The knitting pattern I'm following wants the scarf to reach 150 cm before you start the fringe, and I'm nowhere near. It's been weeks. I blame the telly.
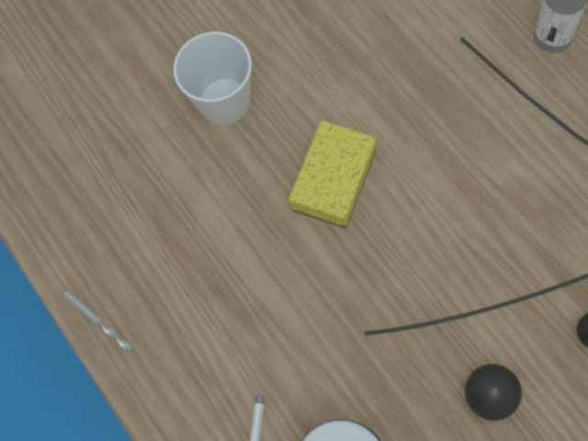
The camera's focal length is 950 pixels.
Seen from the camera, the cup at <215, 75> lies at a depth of 112 cm.
